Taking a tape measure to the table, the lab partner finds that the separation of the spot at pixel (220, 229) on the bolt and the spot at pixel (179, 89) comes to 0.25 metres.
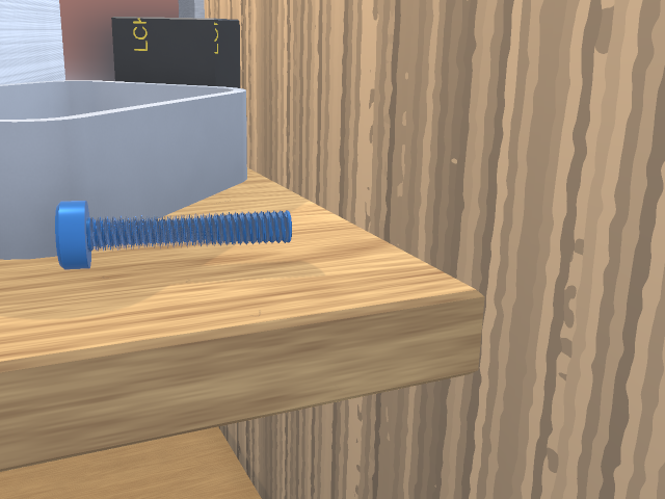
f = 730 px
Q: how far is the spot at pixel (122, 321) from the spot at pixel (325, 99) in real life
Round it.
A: Straight line: 0.78 metres.
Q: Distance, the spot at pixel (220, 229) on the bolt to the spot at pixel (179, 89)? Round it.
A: Using the given value, 0.25 metres.
